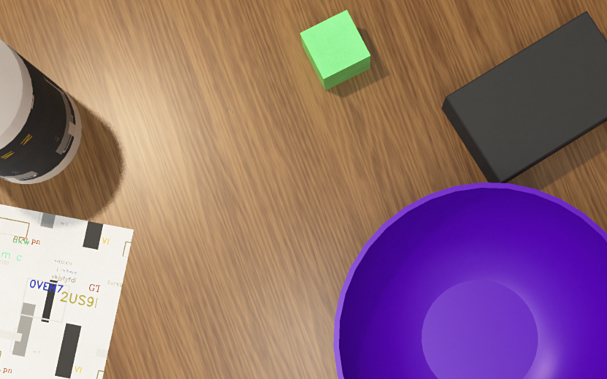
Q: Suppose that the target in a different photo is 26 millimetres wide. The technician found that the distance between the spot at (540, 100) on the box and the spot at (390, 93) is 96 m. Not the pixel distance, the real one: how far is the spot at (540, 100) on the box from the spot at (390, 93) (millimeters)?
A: About 96 millimetres, going by the photo. Is 96 m a typo?
